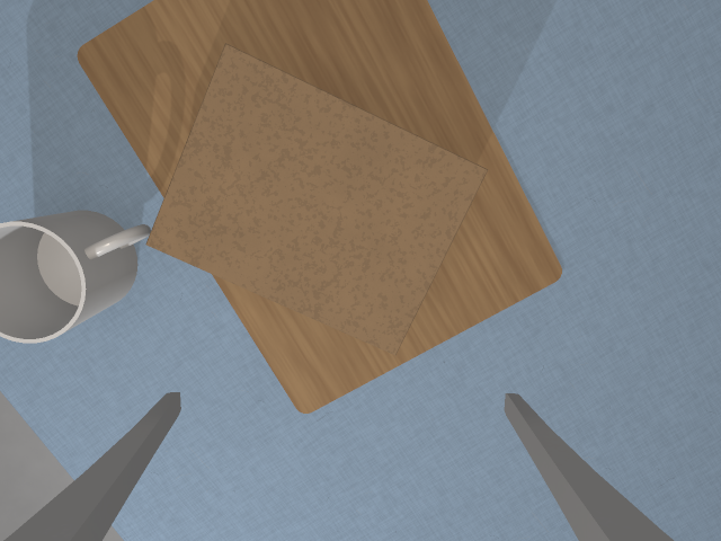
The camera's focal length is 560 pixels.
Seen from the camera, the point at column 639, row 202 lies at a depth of 47.9 cm.
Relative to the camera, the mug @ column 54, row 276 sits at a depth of 48.5 cm.
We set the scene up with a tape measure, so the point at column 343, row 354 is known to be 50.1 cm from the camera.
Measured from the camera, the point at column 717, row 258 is 48.9 cm away.
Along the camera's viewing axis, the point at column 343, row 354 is 50.1 cm out.
